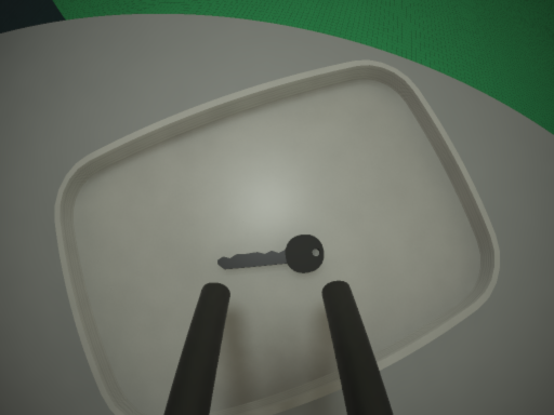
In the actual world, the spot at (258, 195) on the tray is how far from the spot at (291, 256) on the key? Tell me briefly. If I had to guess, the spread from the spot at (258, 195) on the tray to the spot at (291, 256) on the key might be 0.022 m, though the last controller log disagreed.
About 0.037 m apart.
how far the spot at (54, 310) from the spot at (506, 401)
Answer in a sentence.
It's about 0.309 m.
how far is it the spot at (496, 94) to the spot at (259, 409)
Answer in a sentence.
That's roughly 1.755 m.
